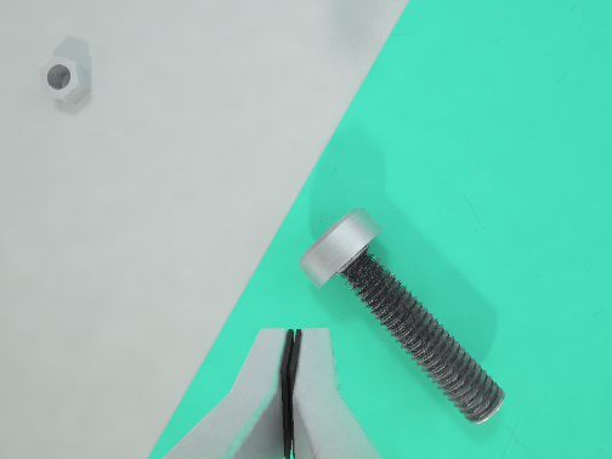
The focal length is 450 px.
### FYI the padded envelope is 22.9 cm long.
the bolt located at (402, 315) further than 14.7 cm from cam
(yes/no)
Yes

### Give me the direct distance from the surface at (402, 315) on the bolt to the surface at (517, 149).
9.3 cm

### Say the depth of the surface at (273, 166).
22.1 cm

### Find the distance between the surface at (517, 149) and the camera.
20.1 cm

